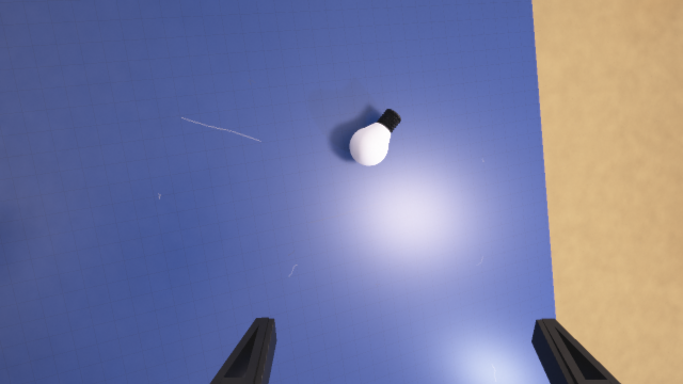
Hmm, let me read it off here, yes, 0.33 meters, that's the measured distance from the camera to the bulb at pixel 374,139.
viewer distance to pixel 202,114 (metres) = 0.312
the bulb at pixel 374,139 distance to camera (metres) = 0.33
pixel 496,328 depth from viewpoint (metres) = 0.416
